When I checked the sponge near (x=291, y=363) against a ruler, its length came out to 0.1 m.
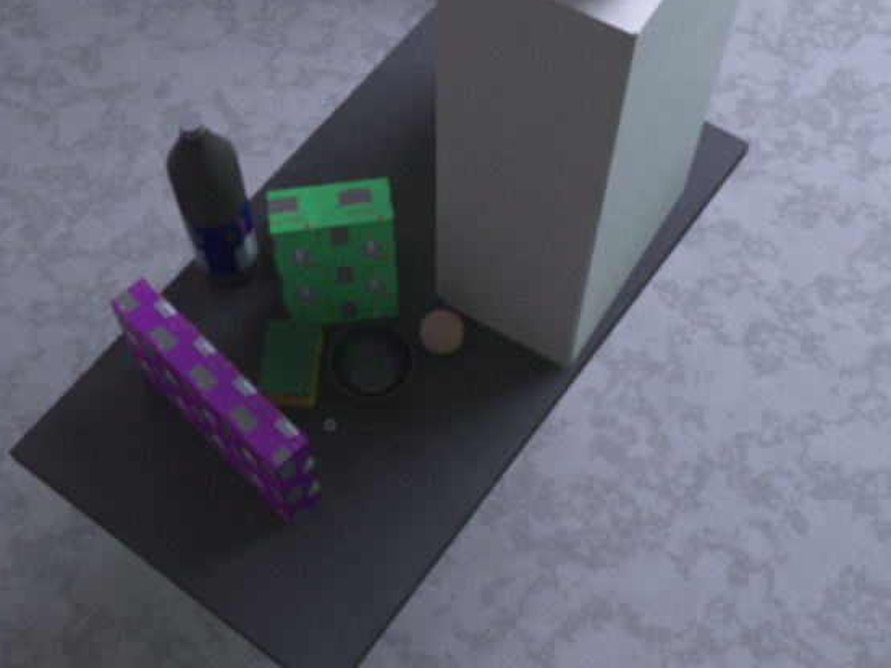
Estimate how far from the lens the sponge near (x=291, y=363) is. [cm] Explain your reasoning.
Real size ≈ 10.0 cm (from the question)
Edge pixels: (284, 405), (296, 322)
Size in pixels = sqrt((296 - 284)^2 + (405 - 322)^2) = 84 px
Focal length ≈ 1230 px
Depth = focal length * real size / size in pixels = 1230 * 10.0 / 84 = 146.4 cm
